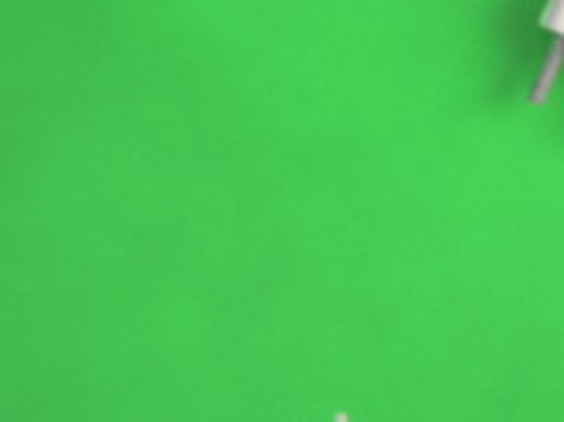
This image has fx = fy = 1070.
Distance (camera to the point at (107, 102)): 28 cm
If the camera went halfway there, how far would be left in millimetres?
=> 140 mm
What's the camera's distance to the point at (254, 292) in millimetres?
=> 286 mm
